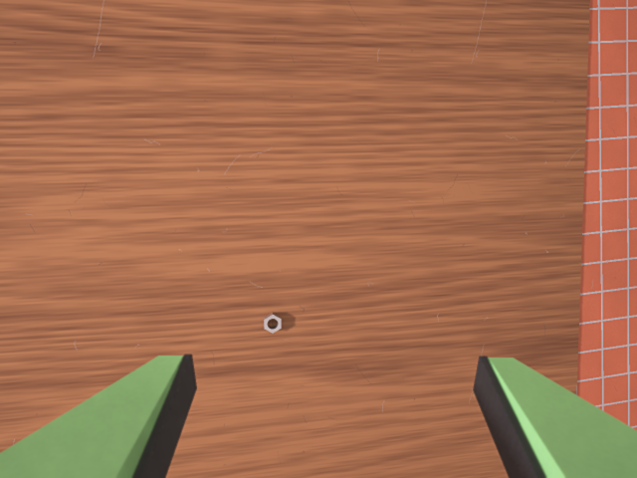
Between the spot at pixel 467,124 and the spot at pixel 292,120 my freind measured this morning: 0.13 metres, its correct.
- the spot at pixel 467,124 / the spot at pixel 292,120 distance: 0.13 metres
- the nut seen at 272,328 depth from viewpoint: 0.33 metres
